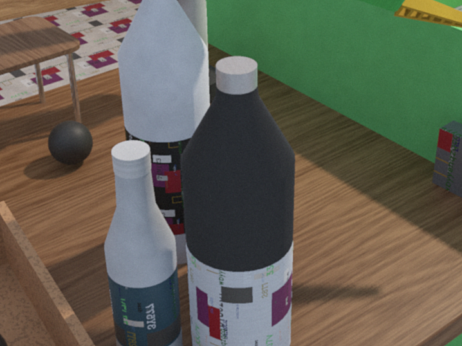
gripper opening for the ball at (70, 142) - 0.055 m
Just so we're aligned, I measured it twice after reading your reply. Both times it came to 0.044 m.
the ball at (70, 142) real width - 0.044 m
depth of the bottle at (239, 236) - 0.483 m
